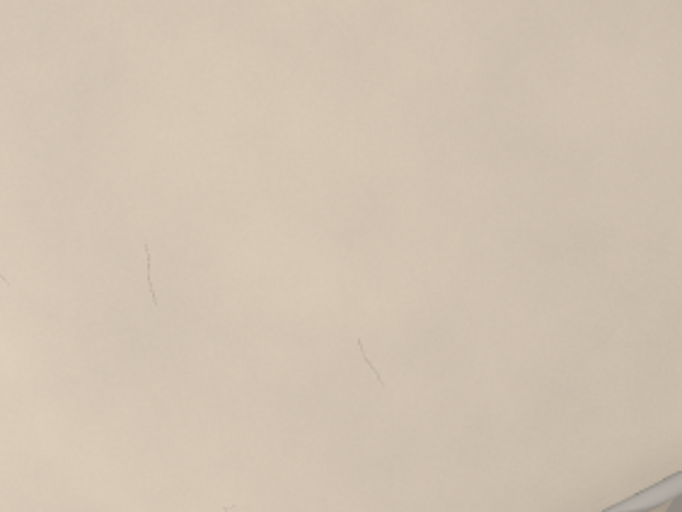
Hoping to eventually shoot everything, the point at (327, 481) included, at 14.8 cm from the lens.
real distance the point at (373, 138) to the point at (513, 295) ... 4.5 cm.
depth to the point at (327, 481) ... 17.6 cm.
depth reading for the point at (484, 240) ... 16.6 cm.
